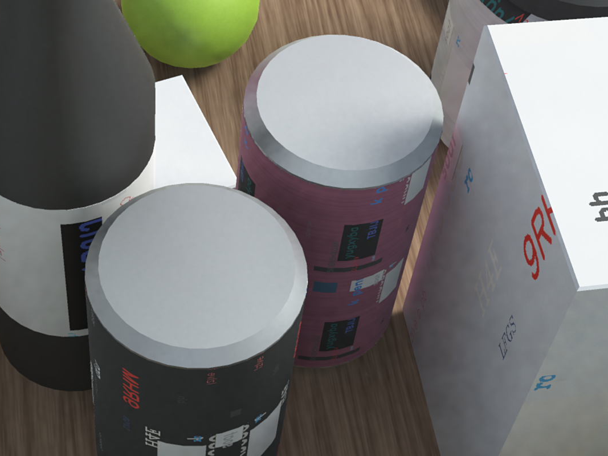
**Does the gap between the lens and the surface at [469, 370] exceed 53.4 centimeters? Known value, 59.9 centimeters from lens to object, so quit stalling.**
Yes.

